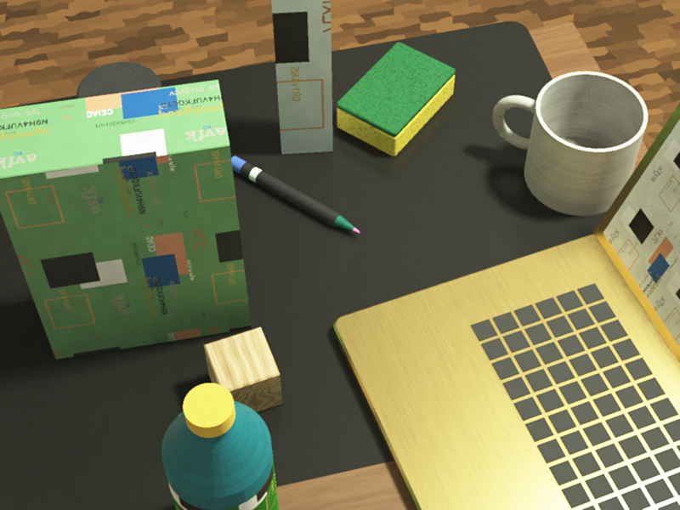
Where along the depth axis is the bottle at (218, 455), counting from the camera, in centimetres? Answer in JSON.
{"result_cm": 71.2}
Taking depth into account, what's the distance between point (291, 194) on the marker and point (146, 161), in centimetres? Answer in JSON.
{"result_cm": 26.1}
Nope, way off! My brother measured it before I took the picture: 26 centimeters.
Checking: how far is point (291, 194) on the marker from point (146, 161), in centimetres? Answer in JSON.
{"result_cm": 26}
